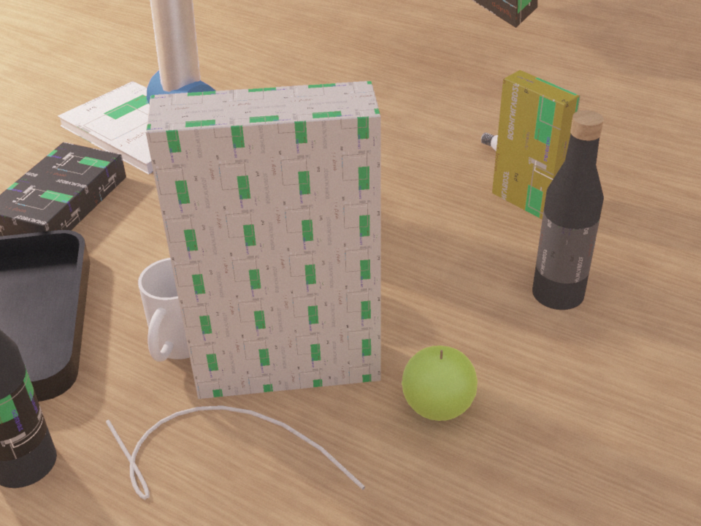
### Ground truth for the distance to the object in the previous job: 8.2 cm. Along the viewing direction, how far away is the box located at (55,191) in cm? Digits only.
112.3

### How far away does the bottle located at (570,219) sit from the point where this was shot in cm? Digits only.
90.8

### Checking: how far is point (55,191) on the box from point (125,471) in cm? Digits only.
43.8

